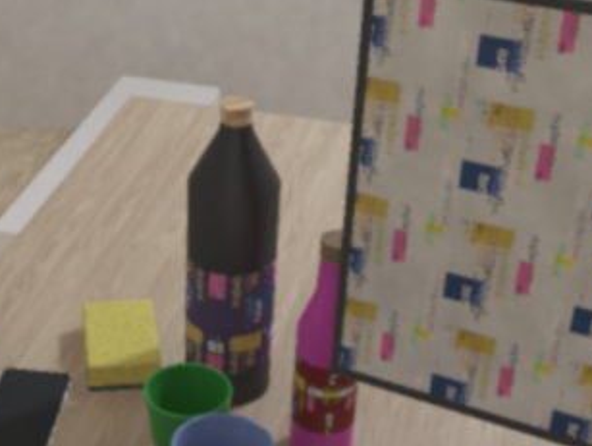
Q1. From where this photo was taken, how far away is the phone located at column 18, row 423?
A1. 1119 mm.

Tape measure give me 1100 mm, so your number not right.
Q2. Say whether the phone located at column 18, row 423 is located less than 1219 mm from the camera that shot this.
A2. Yes.

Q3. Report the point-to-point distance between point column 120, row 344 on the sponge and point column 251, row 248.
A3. 200 mm.

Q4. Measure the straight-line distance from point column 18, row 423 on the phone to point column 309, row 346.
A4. 294 mm.

